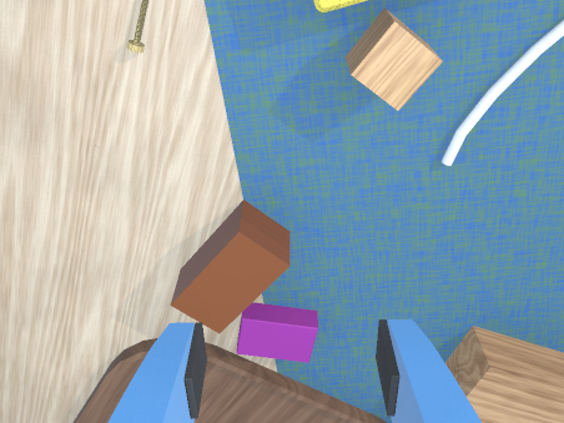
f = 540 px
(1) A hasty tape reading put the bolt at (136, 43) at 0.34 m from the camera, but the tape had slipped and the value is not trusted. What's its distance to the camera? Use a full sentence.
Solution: The bolt at (136, 43) sits 0.234 m from the camera.
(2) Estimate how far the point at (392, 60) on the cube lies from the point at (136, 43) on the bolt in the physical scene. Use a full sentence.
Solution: In the real scene, the point at (136, 43) on the bolt and the point at (392, 60) on the cube are separated by 0.11 m, point to point.
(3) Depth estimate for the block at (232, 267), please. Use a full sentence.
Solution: The z-distance from the camera to the block at (232, 267) is 0.264 m.
